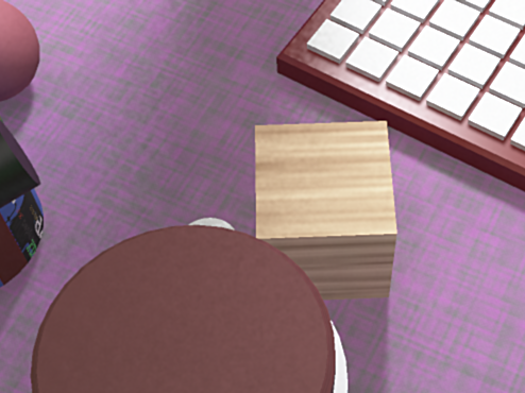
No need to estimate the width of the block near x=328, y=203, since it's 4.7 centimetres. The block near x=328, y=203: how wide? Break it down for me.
True size = 4.7 cm (from the question)
So the width is 4.7 cm.
